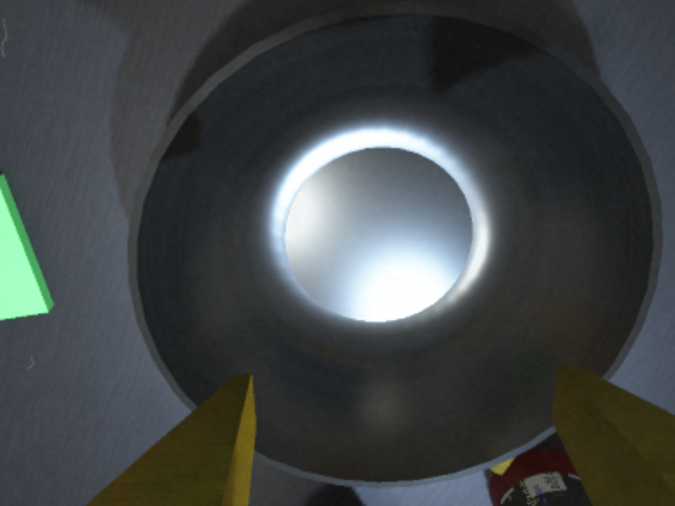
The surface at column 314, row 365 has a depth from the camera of 25 cm.
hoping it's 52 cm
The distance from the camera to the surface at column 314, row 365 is 25 cm.
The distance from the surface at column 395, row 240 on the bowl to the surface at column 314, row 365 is 6 cm.
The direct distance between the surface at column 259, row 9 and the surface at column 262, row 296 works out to 11 cm.
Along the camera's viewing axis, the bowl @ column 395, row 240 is 24 cm out.
